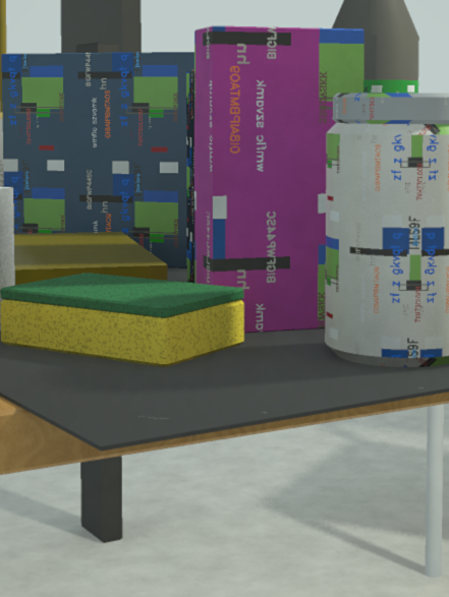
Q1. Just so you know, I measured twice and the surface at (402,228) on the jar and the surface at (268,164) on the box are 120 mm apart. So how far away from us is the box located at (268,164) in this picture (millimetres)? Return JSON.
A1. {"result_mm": 676}

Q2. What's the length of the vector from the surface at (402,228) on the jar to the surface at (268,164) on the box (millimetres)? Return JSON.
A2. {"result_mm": 120}

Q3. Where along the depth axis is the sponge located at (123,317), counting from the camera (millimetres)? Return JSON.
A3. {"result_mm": 608}

